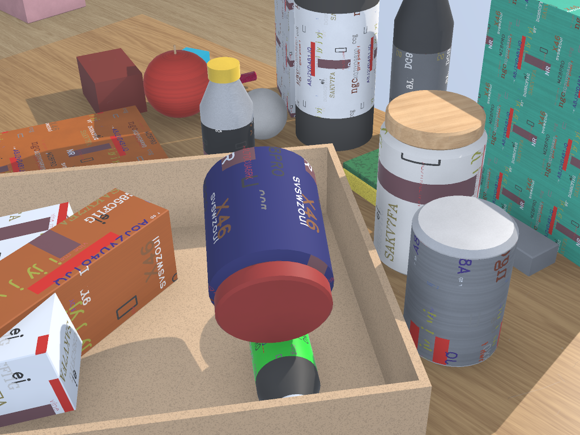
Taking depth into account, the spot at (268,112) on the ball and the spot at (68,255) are 32.6 cm apart.
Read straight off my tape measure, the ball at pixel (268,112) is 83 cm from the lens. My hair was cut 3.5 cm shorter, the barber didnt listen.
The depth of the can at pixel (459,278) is 52.3 cm.
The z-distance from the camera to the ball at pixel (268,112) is 83 cm.
